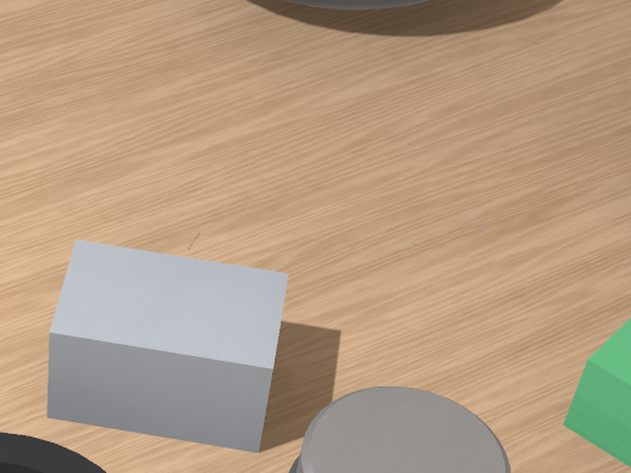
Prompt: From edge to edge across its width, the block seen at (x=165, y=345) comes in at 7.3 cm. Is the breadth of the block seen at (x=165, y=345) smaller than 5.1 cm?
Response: no

